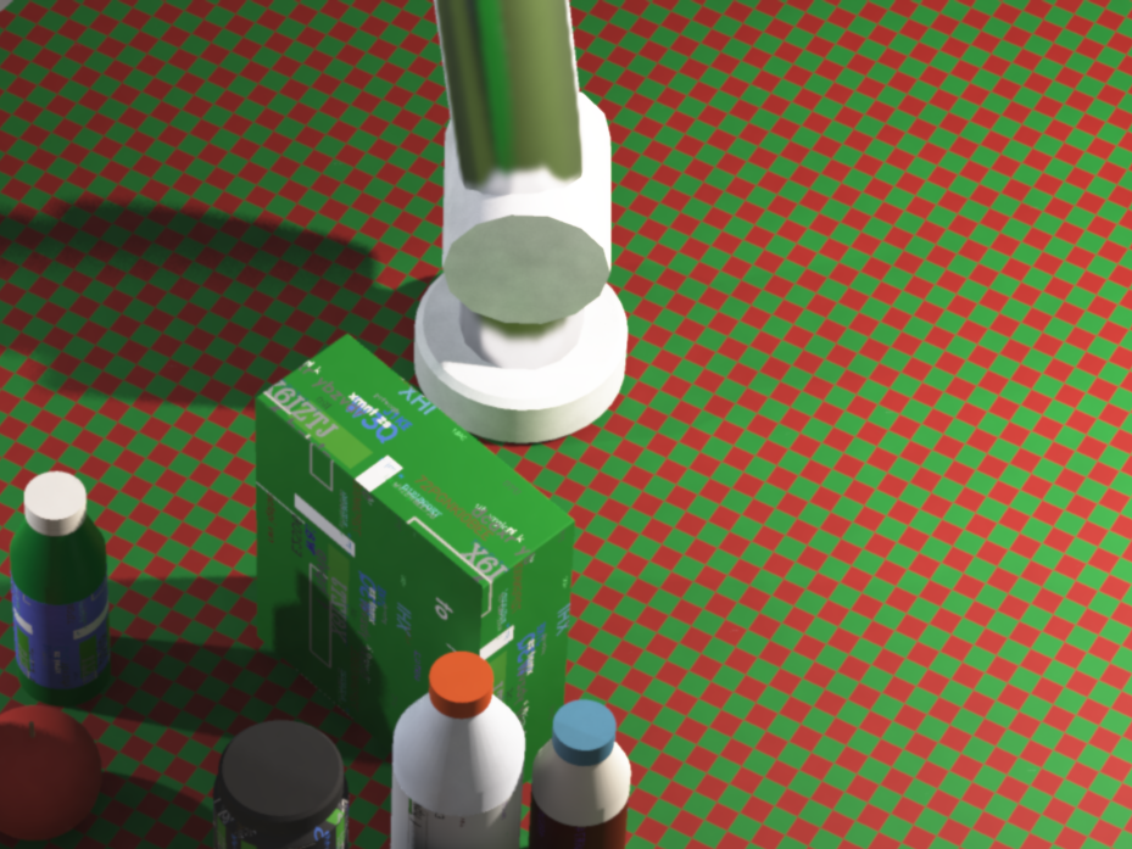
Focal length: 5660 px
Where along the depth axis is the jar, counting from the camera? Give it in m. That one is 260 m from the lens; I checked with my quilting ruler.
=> Roughly 2.65 m. The 260 m figure must have the wrong number or unit.
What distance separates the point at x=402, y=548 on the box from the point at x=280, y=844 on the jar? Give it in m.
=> 0.16 m
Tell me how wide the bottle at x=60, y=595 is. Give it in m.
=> 0.05 m
